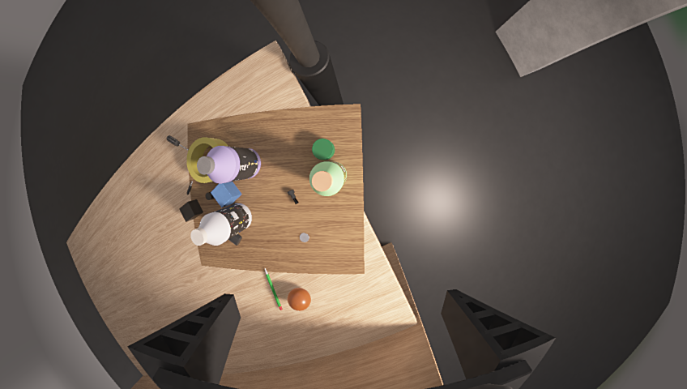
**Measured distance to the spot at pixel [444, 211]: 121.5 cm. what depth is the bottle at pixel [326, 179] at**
37.1 cm.

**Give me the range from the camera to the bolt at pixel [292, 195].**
53.5 cm.

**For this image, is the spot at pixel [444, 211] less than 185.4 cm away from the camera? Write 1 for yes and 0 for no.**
1

